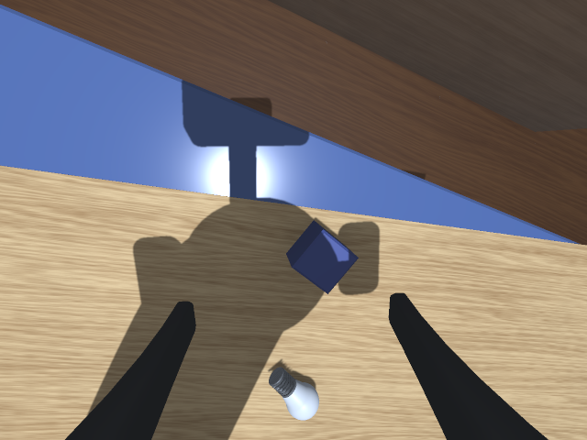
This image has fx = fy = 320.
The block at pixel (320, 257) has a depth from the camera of 0.186 m.
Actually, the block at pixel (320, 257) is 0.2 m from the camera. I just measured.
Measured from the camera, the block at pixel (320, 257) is 0.2 m away.
